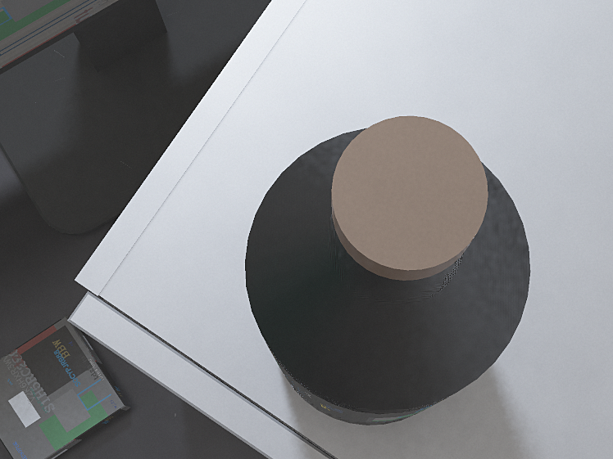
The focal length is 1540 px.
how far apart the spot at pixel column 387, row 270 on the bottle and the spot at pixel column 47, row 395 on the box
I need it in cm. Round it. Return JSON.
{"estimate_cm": 74}
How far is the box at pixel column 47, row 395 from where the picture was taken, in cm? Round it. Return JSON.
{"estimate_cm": 101}
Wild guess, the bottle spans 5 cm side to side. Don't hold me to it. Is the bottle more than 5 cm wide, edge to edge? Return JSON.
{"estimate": true}
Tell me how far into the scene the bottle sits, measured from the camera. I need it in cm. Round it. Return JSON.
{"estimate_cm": 30}
